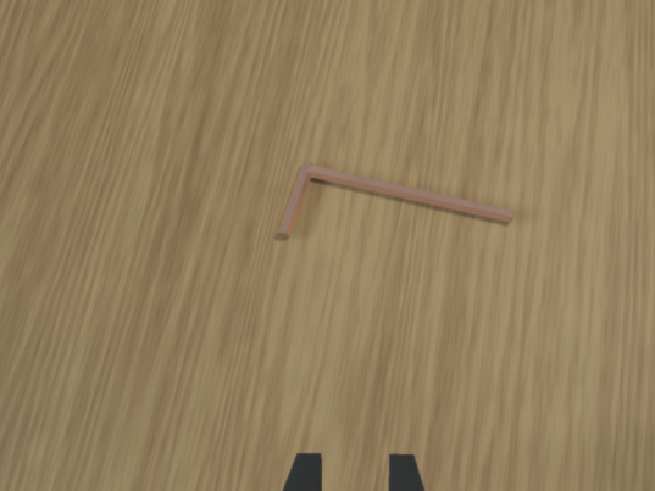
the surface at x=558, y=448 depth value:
0.184 metres.
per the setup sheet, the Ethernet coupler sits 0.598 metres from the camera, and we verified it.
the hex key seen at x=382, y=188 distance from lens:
0.216 metres.
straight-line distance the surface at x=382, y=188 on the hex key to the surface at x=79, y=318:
0.102 metres.
